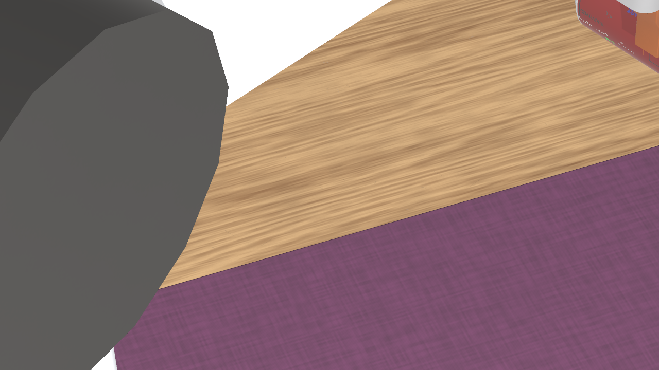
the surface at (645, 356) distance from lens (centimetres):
110.4
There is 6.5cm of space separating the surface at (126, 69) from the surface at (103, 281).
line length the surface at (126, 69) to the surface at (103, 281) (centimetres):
6.5
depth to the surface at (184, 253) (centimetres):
226.8
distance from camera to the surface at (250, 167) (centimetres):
235.4
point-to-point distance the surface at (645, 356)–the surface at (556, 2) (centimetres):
140.3
